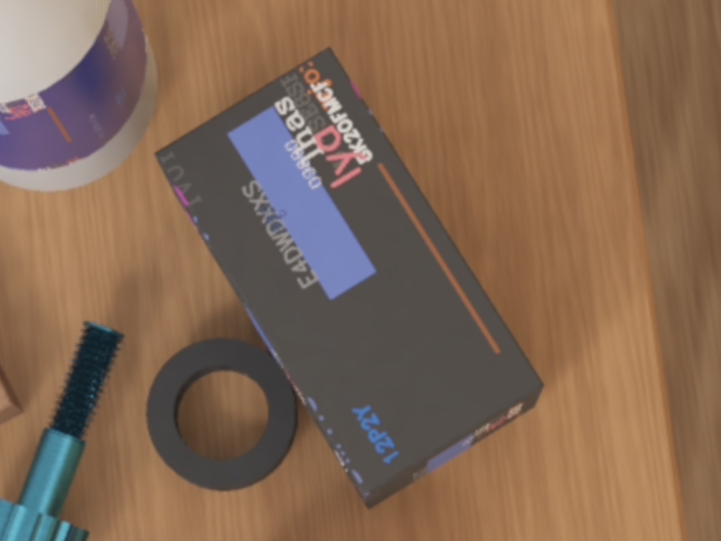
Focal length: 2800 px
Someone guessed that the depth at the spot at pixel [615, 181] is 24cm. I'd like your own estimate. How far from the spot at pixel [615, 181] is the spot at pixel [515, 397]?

11.8cm

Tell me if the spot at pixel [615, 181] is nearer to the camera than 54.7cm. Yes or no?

No

